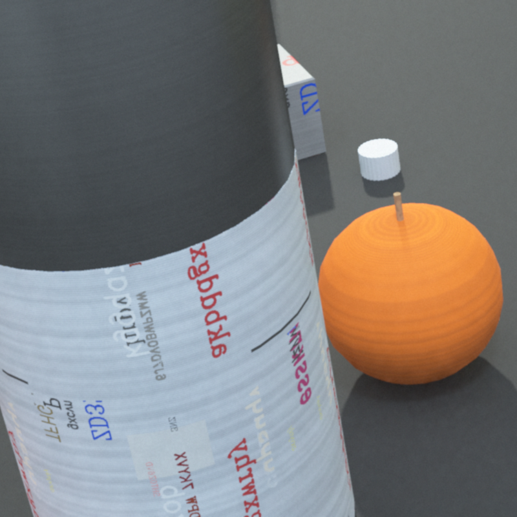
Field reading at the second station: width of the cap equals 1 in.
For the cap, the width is 1 in.
